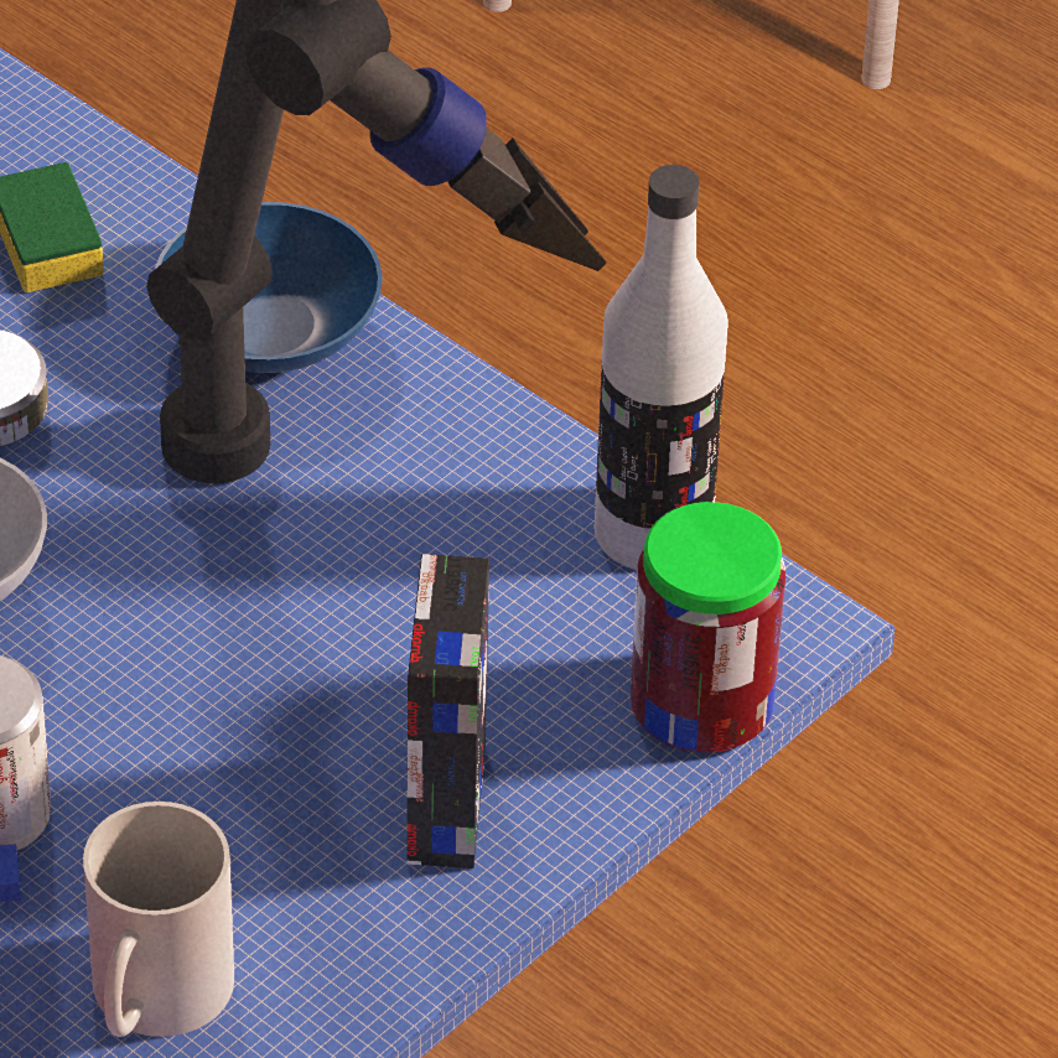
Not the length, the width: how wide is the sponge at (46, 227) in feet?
0.2
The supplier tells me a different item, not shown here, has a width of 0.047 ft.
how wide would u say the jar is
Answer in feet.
0.3
